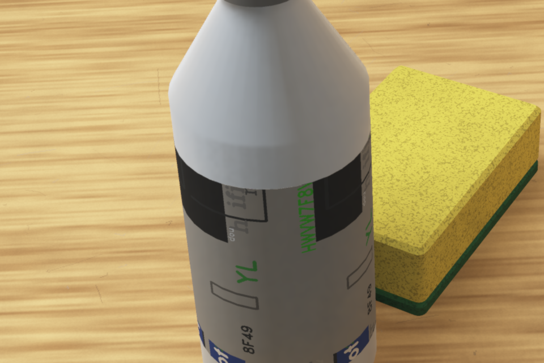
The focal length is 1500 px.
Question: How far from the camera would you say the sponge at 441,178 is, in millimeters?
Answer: 585

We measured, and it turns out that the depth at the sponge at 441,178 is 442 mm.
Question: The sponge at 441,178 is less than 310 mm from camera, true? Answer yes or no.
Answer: no

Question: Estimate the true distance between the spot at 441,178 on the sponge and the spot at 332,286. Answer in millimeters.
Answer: 72

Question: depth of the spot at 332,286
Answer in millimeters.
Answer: 384

